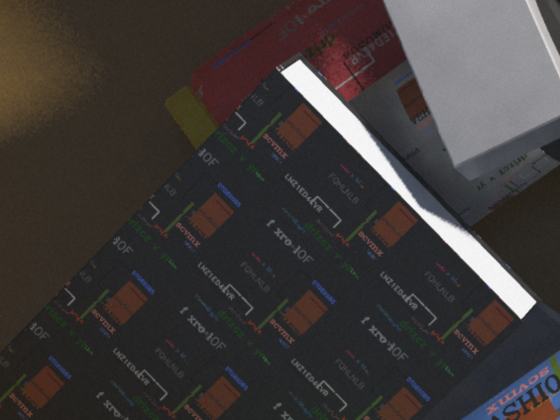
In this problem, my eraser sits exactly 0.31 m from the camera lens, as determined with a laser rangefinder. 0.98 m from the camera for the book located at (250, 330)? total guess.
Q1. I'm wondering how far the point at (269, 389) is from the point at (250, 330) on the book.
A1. 0.03 m

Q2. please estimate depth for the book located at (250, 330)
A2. 1.45 m

